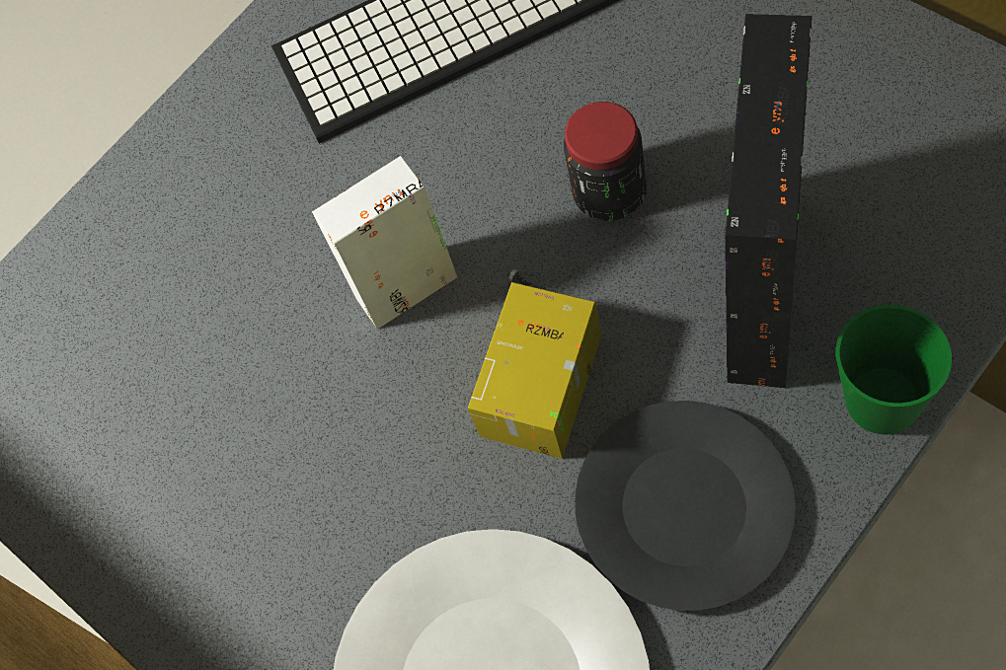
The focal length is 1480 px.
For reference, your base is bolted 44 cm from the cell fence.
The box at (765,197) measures 4.8 cm across.
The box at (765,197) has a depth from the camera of 105 cm.
